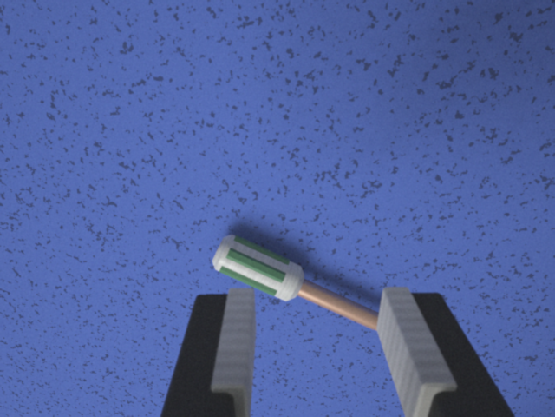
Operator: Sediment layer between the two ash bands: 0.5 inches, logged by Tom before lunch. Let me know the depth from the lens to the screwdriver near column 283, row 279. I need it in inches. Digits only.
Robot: 6.5
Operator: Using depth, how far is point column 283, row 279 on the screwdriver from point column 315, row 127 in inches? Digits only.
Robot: 2.8
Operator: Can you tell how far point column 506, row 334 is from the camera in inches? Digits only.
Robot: 7.3
